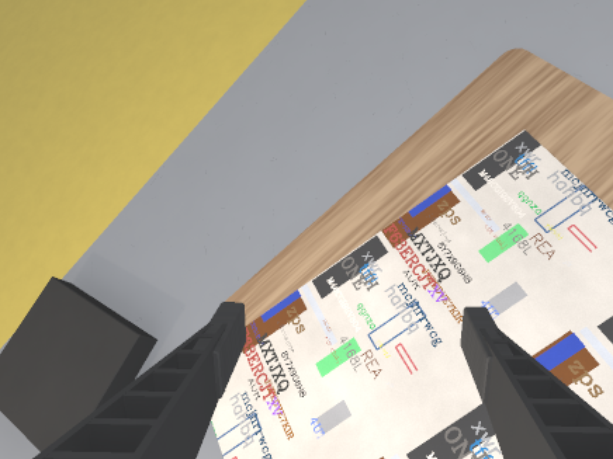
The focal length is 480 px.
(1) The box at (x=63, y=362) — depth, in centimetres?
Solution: 39.7cm
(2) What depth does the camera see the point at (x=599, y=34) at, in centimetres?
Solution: 32.8cm
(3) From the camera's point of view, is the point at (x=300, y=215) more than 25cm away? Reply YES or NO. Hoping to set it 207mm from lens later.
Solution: YES
